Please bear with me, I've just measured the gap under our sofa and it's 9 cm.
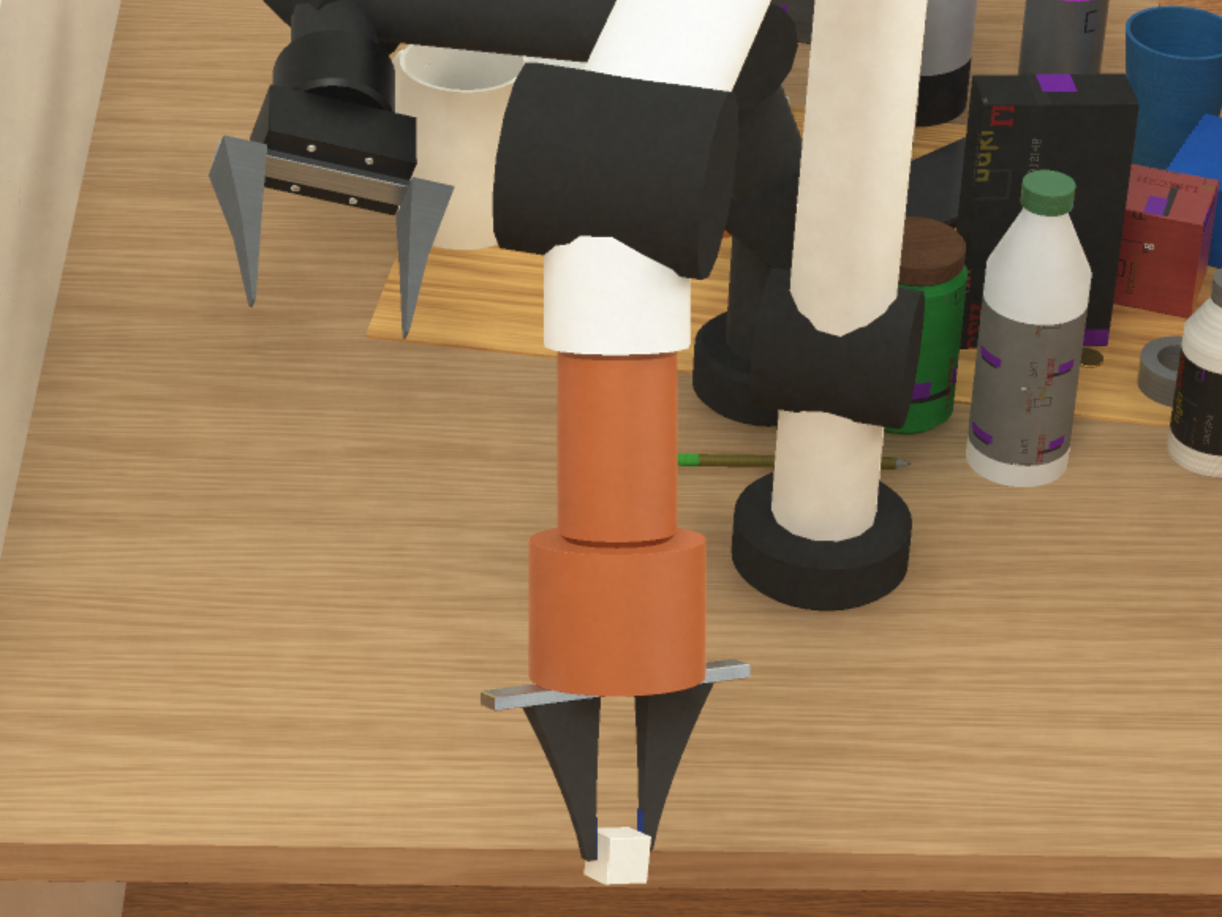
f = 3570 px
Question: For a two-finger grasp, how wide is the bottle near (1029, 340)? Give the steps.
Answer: Distance ≈ 204.3 cm
Edge pixels: (981, 322), (1083, 334)
Size in pixels = √((1083 - 981)² + (334 - 322)²) = 103 px
Actual size = distance · size in pixels / focal length = 204.3 · 103 / 3570 = 5.9 cm
